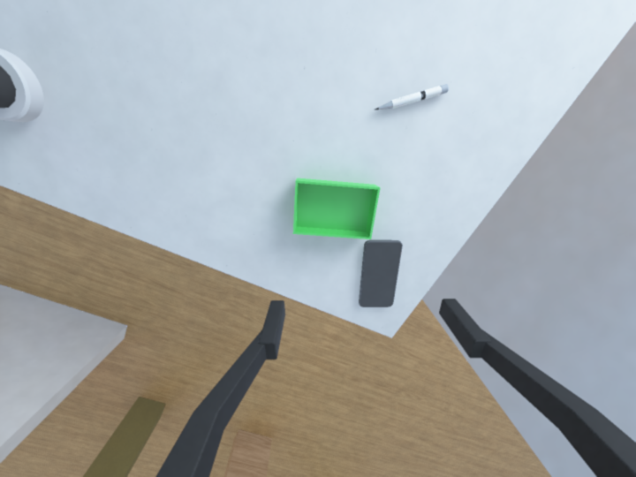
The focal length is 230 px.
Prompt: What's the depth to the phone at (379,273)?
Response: 44.1 centimeters

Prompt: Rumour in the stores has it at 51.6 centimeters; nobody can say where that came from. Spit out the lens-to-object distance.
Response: 44.1 centimeters

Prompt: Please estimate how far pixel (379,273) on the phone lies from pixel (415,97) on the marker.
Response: 29.1 centimeters

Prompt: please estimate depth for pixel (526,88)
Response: 34.2 centimeters

